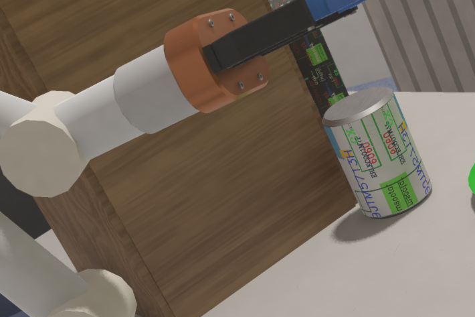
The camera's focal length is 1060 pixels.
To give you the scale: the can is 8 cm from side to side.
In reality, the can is 8 cm wide.
